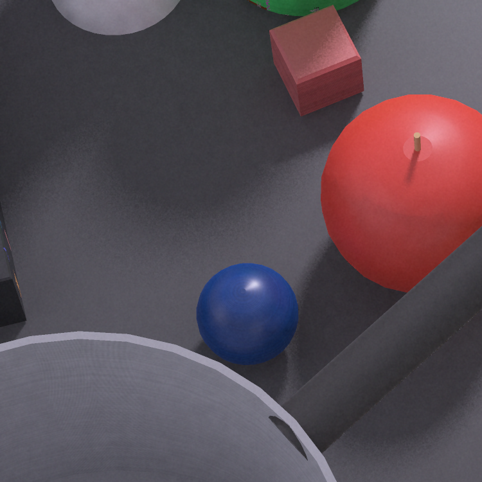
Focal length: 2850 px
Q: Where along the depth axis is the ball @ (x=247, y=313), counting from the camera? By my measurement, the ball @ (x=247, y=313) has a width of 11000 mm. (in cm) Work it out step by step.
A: 11000 mm can't be right, so I'll go by the picture.
Real size ≈ 3.9 cm
Endpoints: (198, 326), (296, 301)
Size in the image = √((296 − 198)² + (326 − 301)²) = 101 px
Depth = focal length × real size / size in the image = 2850 × 3.9 / 101 = 110.0 cm
